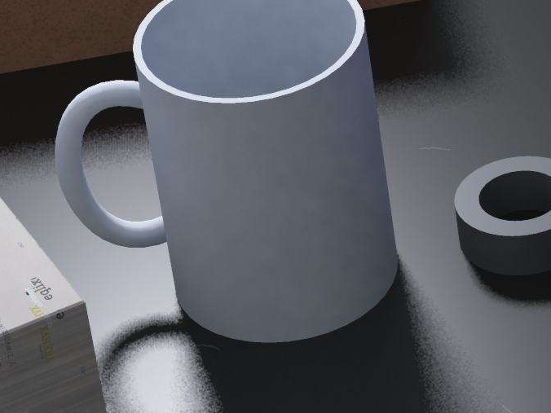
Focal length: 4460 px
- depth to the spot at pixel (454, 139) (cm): 178
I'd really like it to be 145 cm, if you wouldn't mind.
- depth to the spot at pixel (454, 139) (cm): 178
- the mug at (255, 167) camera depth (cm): 164
